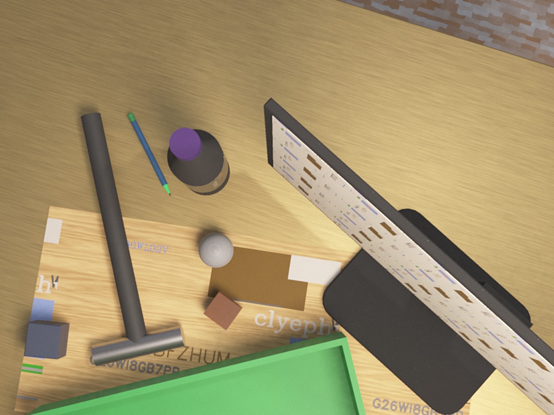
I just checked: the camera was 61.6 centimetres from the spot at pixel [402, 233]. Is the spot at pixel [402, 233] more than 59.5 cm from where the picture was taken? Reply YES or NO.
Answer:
YES
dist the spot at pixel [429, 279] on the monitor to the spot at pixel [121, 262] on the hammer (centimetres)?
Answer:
47.1 cm
